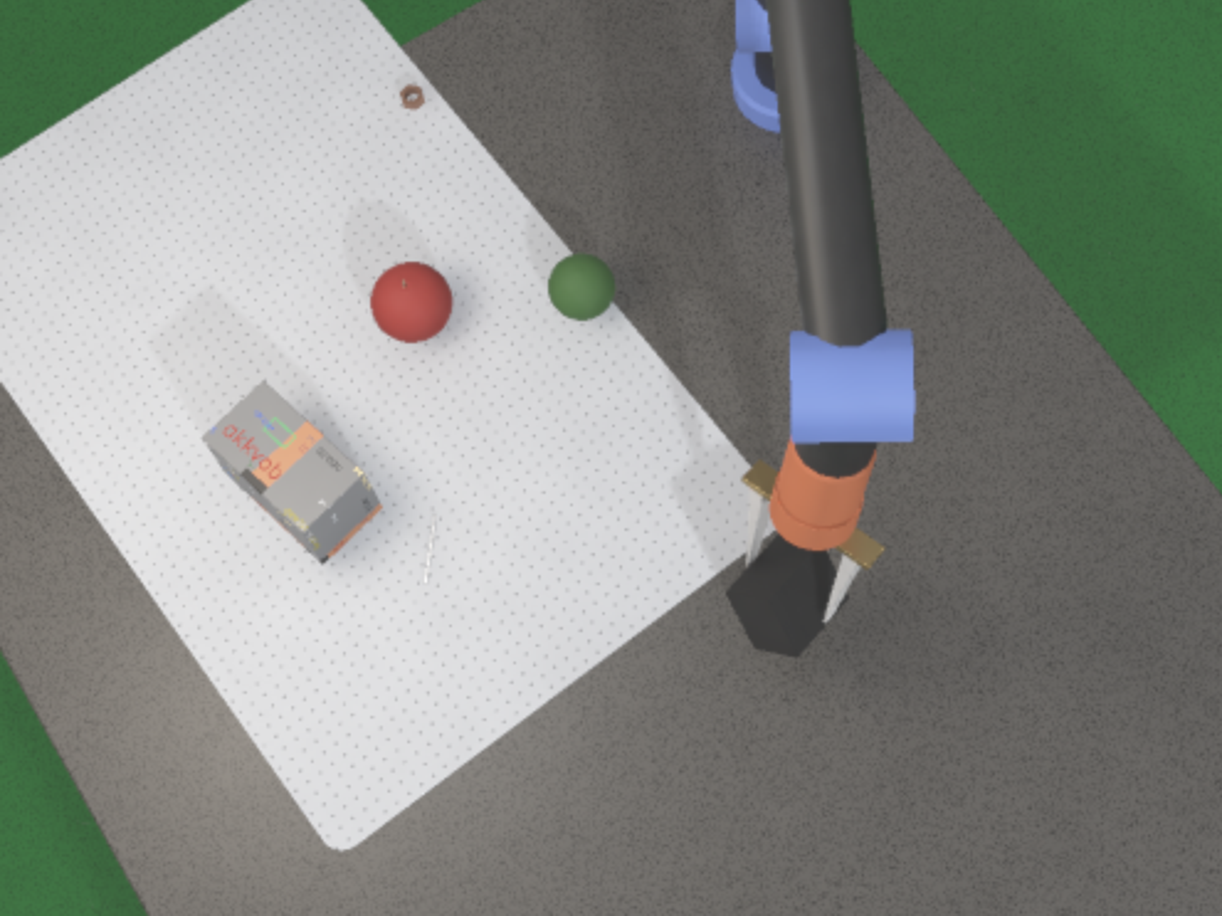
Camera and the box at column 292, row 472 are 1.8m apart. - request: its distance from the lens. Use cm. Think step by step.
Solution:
Distance = 180.0 cm (as stated)
Answer: 180.0 cm
